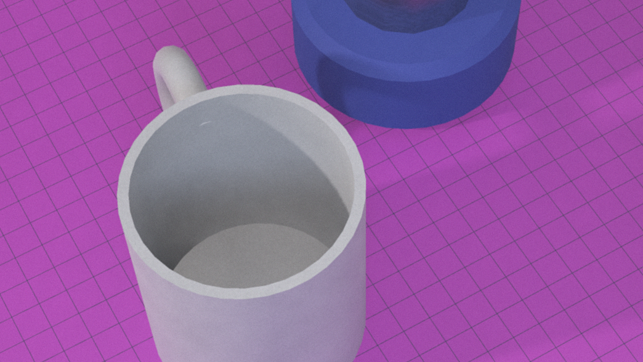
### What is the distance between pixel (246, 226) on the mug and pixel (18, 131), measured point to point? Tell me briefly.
Roughly 8.6 centimeters in a straight line.

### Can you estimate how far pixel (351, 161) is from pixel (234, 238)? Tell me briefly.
8.3 centimeters

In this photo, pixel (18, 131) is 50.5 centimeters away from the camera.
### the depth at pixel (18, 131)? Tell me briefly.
50.5 centimeters from the camera.

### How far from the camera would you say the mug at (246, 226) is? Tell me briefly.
48 centimeters.

